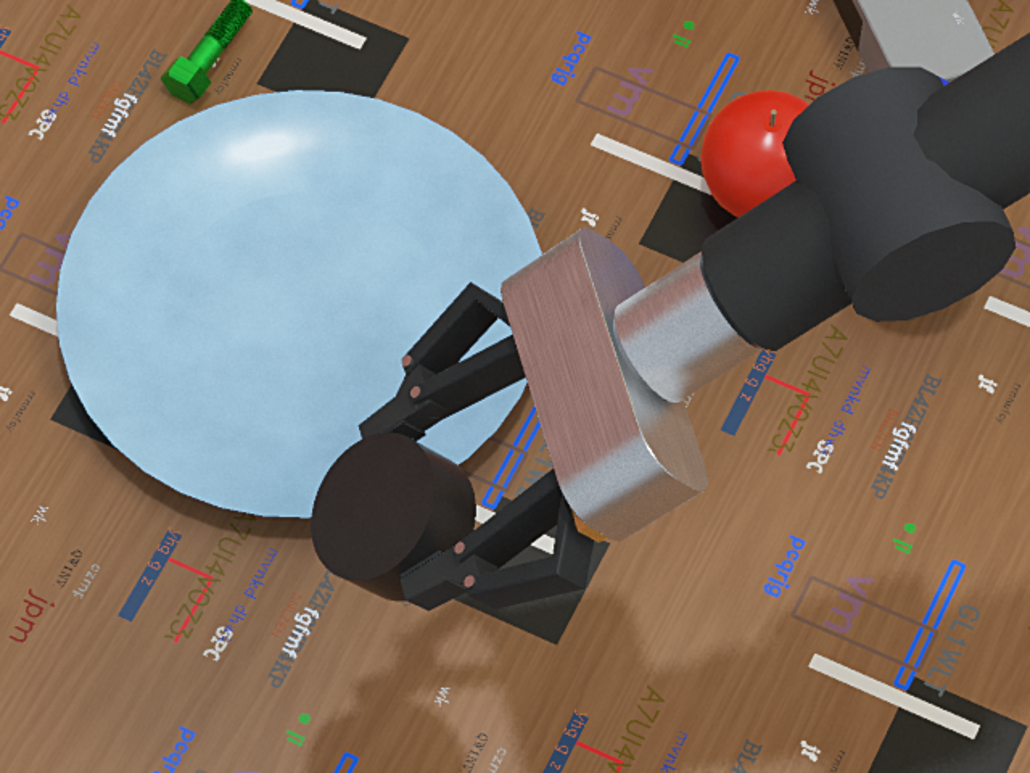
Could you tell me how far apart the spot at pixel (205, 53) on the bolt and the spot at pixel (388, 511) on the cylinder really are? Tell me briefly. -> Close to 0.38 m.
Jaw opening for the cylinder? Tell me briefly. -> Approximately 0.06 m.
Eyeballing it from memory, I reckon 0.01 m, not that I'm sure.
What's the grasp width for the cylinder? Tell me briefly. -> Close to 0.06 m.
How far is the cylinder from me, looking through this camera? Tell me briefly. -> Close to 1.41 m.
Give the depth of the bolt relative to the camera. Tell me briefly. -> It's roughly 1.72 m from the lens.
